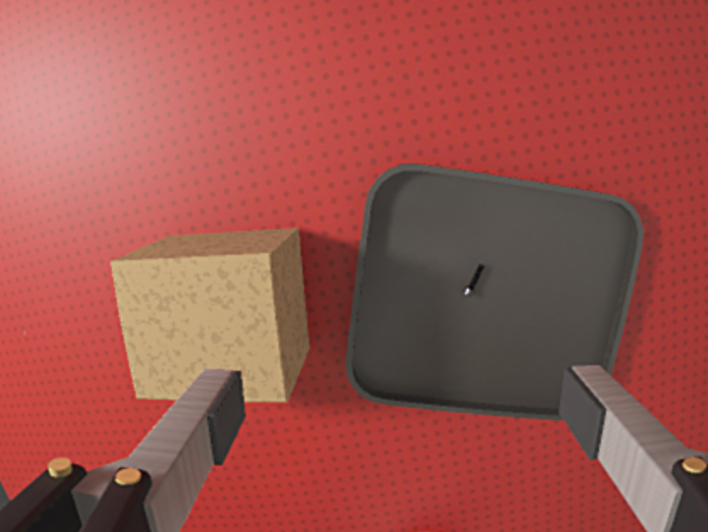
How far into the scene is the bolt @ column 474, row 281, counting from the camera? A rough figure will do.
Somewhere near 29 cm.
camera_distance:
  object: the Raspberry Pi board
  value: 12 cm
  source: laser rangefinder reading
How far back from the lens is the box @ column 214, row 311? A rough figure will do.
Its depth is about 24 cm.
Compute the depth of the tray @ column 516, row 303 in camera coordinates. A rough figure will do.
30 cm, roughly.
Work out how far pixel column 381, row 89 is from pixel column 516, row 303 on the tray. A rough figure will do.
Around 14 cm, point to point.
